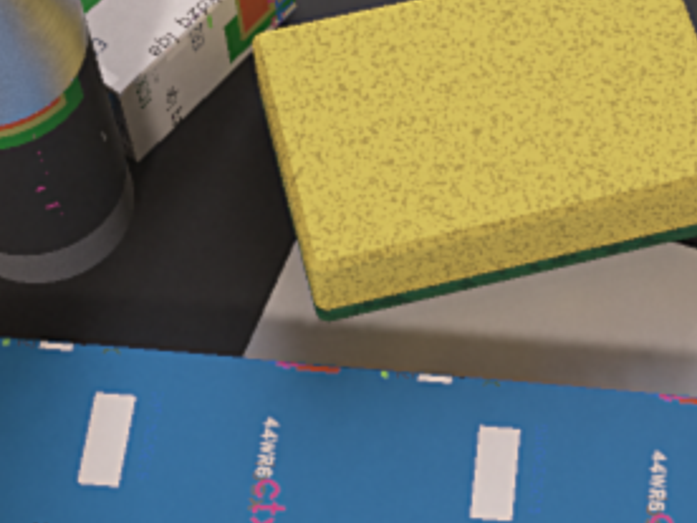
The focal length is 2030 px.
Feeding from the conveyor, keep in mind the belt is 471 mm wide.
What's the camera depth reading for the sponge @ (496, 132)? About 517 mm
